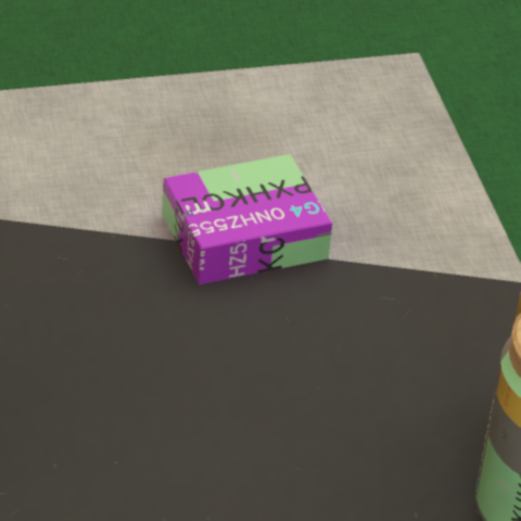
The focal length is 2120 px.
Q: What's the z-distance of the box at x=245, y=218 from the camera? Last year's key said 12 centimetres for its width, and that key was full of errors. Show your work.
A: True span ~ 8.9 cm
Edges: (171, 233), (319, 203)
Apparent span = sqrt((319 - 171)**2 + (233 - 203)**2) = 151 px
Depth = focal length * true span / apparent span = 2120 * 8.9 / 151 = 125.0 cm
